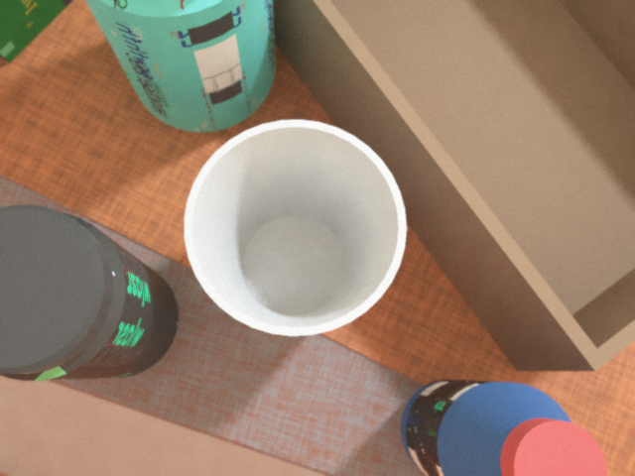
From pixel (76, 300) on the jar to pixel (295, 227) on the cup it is 0.161 m.
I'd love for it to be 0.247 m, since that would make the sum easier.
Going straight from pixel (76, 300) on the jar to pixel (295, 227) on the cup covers 0.161 m.
